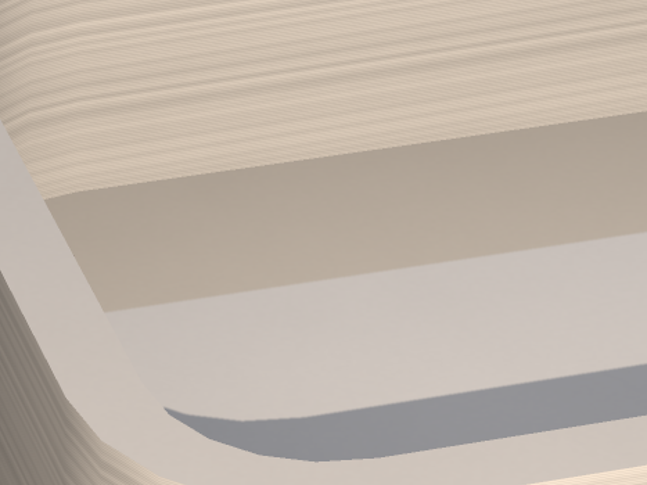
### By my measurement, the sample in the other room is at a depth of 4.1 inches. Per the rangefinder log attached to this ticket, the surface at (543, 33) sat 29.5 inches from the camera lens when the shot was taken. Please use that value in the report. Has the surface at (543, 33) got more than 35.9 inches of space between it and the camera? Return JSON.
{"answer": false}

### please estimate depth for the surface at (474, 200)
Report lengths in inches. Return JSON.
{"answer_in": 29.2}

